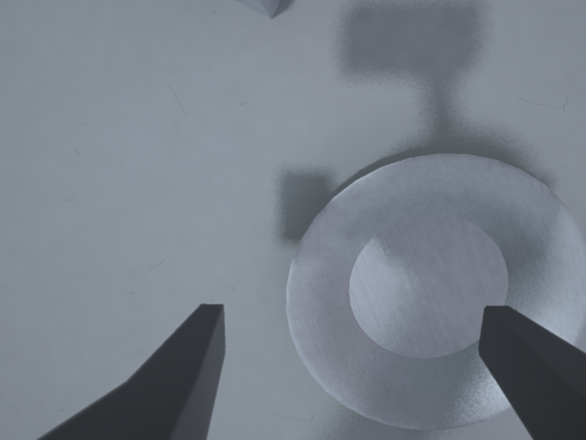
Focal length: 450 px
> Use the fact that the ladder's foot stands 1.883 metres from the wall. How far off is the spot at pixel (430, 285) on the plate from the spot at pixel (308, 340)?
Just about 0.069 metres.
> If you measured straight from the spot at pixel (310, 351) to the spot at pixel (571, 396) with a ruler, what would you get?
I'd say 0.151 metres.
